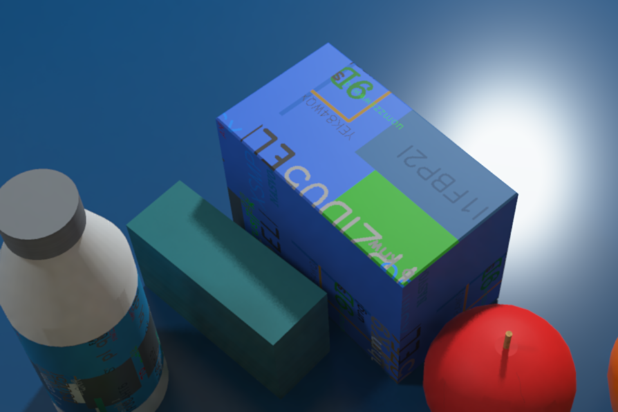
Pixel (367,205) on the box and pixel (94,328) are 4.6 inches apart.
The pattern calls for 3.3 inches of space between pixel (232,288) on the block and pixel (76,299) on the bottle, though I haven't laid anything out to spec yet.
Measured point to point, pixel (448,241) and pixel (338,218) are 1.7 inches apart.
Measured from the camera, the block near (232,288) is 18 inches away.
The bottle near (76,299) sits 15.5 inches from the camera.
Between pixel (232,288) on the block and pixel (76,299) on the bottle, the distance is 3.2 inches.
